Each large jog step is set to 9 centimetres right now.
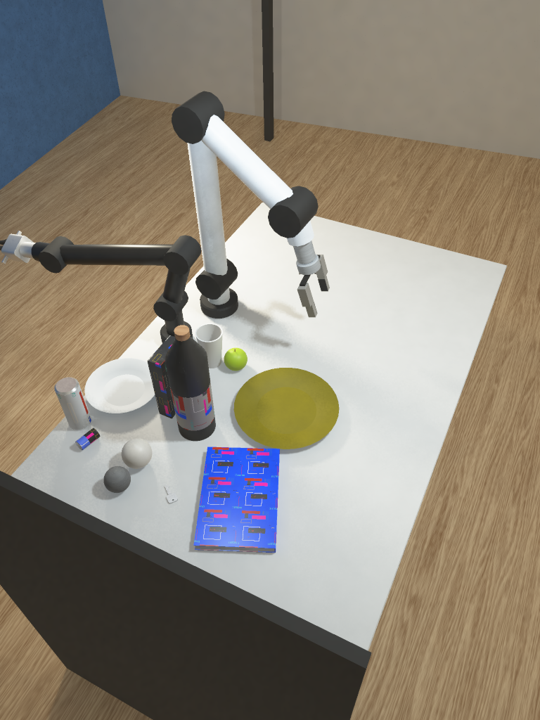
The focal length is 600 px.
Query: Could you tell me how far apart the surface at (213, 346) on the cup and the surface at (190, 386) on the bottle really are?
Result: Around 25 centimetres.
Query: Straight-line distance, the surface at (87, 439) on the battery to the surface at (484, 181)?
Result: Around 338 centimetres.
